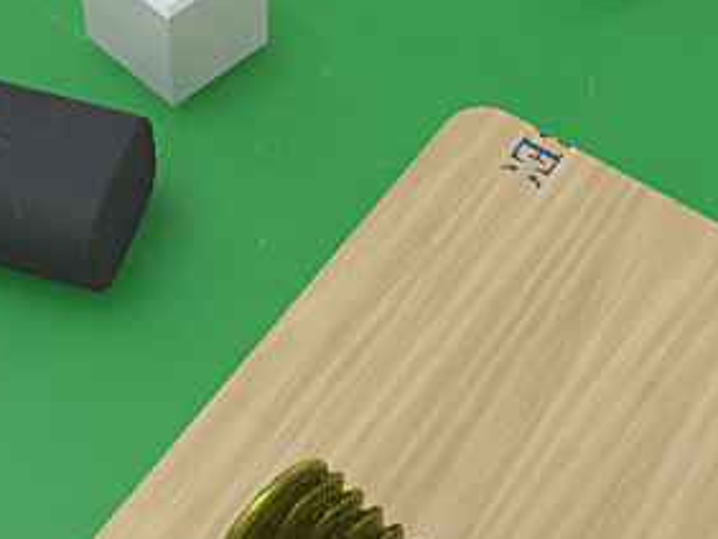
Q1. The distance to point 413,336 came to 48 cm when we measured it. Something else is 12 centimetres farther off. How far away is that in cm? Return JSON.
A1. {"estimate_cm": 60}

